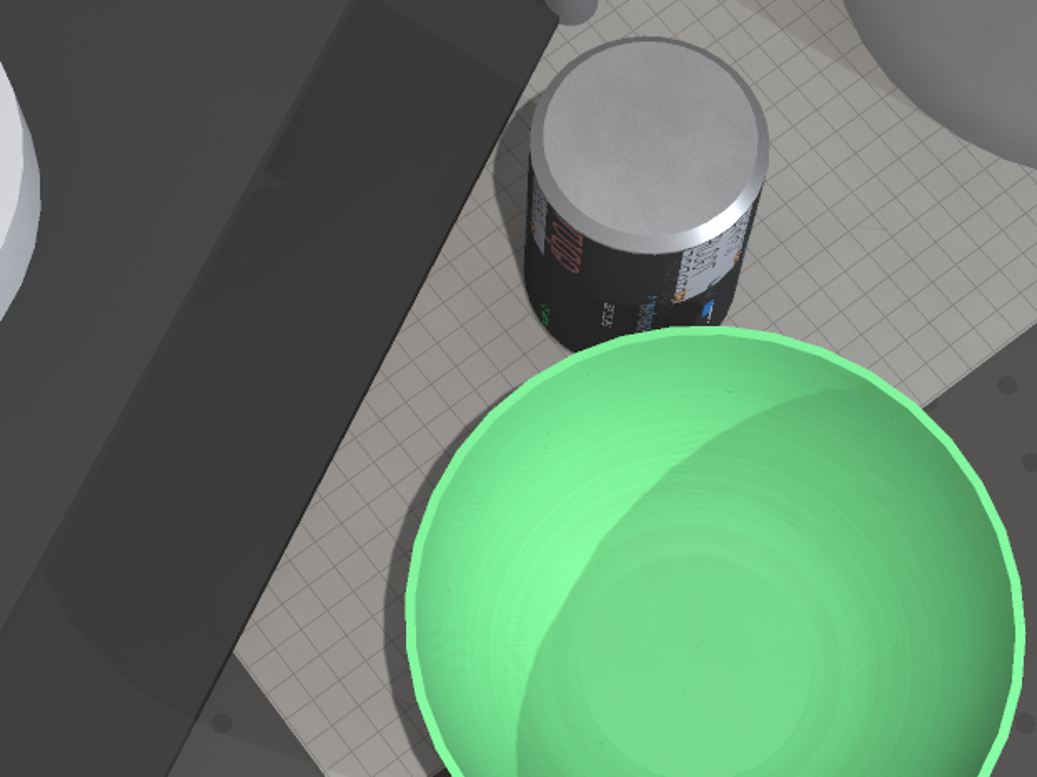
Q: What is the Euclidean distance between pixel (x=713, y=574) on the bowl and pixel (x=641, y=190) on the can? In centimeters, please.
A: 14.3 cm
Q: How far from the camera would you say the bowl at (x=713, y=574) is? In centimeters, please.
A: 81.1 cm
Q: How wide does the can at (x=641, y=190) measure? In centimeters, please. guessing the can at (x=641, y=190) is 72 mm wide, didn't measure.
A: 7 cm
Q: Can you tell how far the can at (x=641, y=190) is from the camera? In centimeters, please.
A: 74.3 cm
